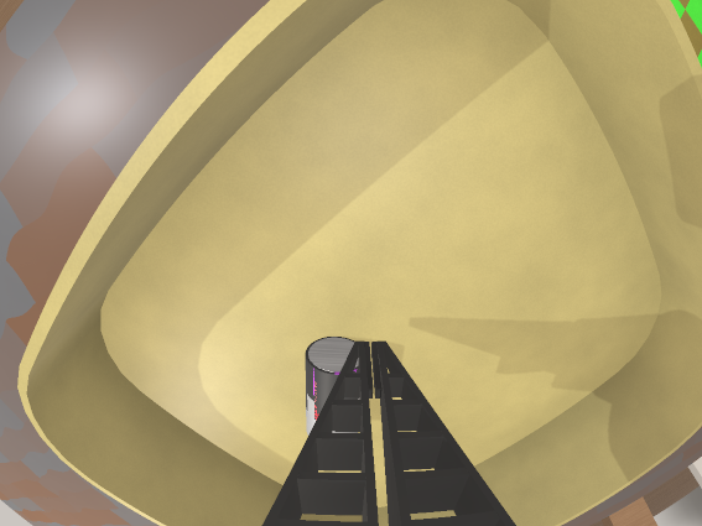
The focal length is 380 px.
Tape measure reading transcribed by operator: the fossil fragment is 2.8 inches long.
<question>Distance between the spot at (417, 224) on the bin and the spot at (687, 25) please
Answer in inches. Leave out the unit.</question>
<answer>6.9</answer>
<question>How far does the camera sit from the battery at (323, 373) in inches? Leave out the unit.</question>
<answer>5.7</answer>
